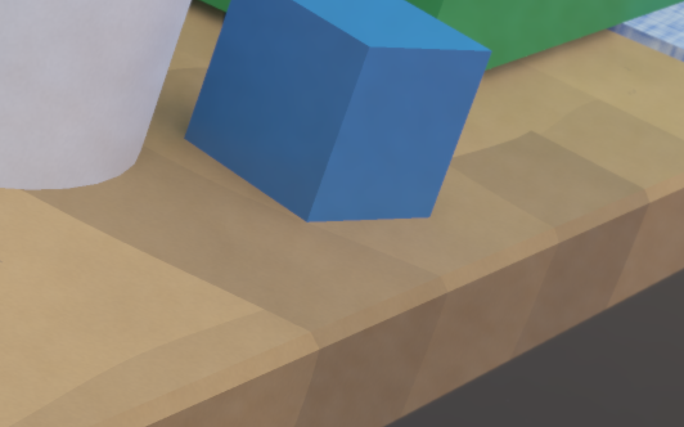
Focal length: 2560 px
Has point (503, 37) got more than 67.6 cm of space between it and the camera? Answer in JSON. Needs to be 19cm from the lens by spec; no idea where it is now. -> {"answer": false}
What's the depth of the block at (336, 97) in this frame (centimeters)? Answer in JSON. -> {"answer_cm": 40.9}
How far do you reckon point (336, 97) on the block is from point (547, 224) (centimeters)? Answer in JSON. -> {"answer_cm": 6.3}
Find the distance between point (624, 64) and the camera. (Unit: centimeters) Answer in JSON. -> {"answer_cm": 58.5}
